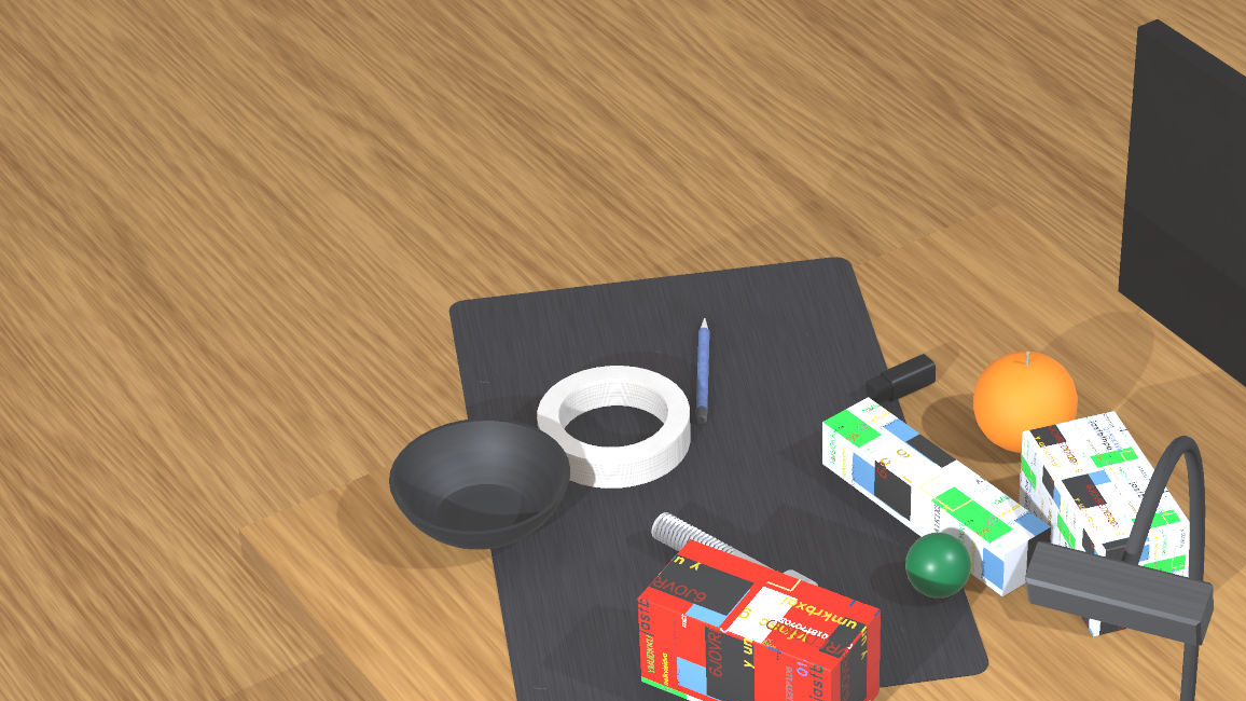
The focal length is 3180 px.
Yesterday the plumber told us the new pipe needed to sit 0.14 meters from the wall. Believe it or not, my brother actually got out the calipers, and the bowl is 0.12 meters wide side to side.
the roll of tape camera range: 2.25 meters
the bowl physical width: 0.12 meters
